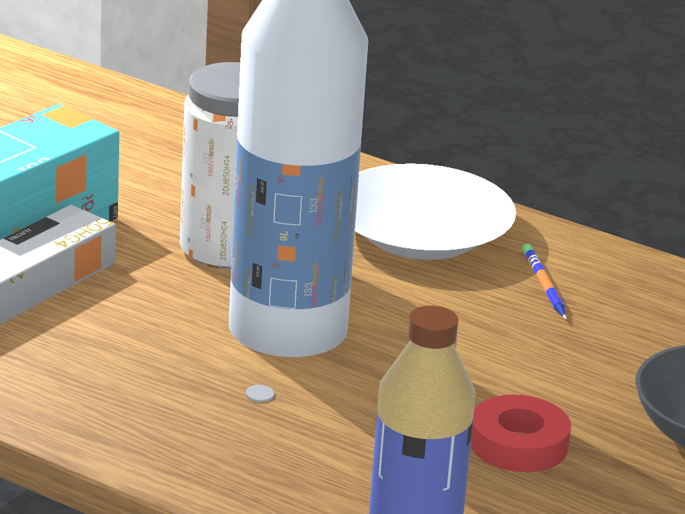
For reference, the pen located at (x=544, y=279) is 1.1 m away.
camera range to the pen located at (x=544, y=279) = 1.1 m
